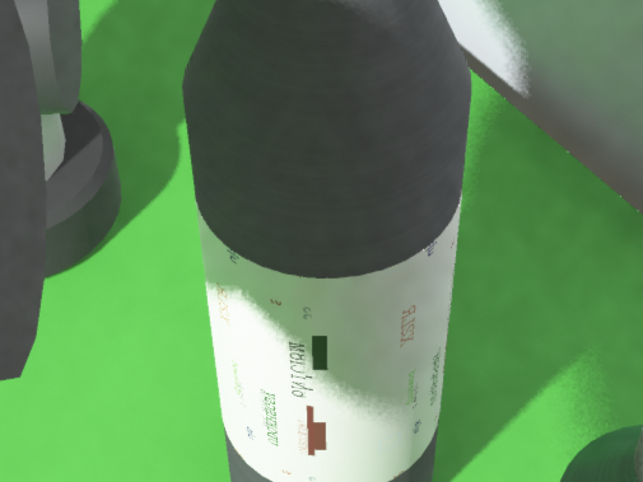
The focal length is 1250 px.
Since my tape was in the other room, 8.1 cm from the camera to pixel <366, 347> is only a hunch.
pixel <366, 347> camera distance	35.3 cm.
